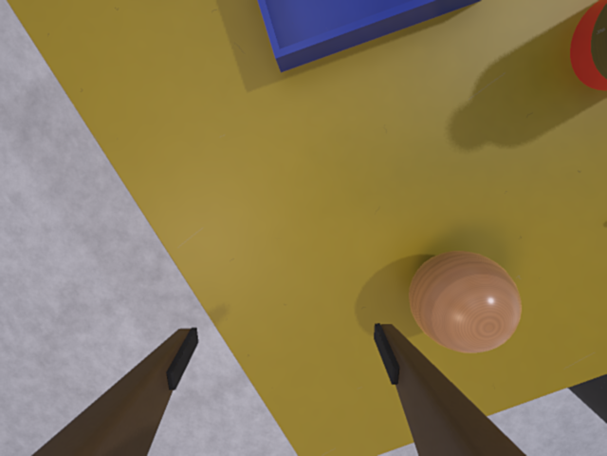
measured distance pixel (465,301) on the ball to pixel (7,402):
214.1 cm
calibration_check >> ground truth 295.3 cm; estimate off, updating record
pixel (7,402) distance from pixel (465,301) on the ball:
295.3 cm
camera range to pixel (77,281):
174.9 cm
